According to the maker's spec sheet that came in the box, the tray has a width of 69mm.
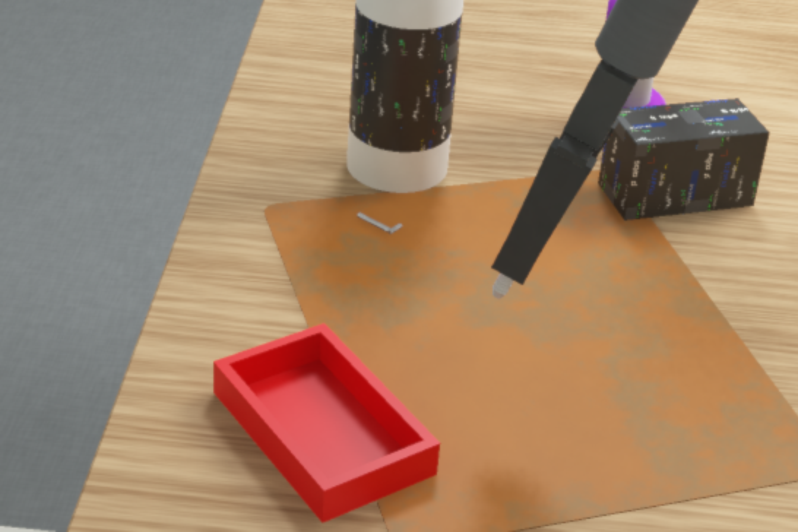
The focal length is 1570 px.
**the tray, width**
69mm

